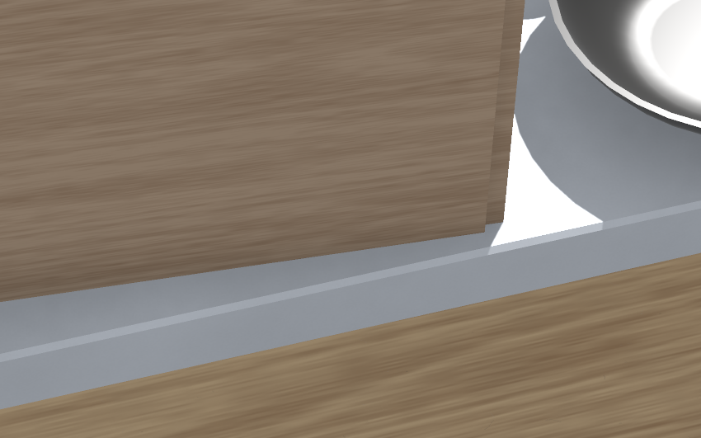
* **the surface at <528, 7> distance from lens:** 98 cm
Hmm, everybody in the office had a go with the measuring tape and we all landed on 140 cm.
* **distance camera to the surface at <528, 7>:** 140 cm
